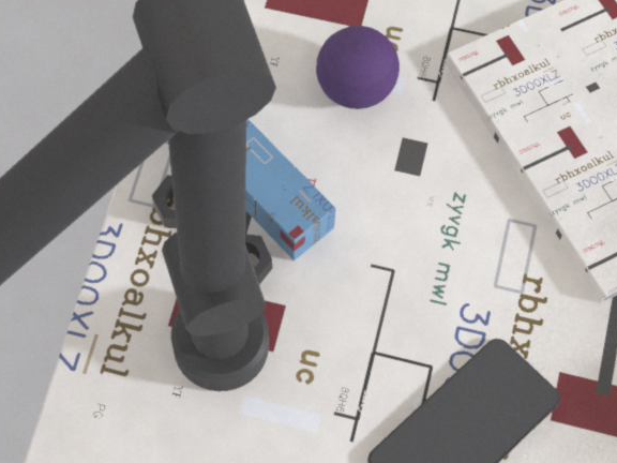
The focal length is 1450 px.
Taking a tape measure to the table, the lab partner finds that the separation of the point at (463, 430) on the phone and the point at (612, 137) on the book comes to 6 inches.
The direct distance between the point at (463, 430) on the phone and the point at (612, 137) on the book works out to 6 inches.
